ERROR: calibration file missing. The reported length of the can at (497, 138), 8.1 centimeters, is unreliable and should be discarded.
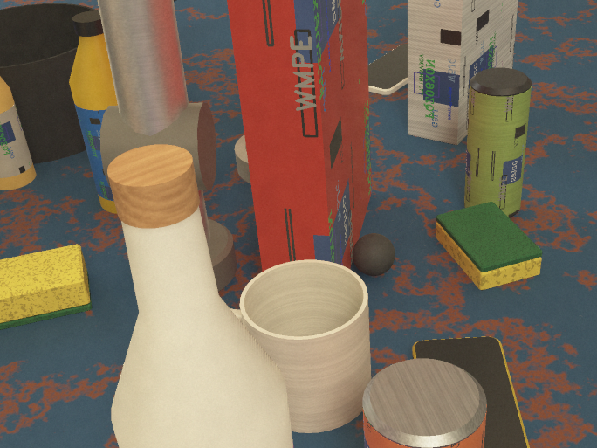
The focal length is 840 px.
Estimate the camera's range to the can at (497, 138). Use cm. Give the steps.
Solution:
Physical size ≈ 11.9 cm
Edges: (490, 201), (502, 68)
Size in pixels = √((502 - 490)² + (201 - 68)²) = 134 px
Distance from the camera = focal length · physical size / size in pixels = 840 · 11.9 / 134 = 74.6 cm
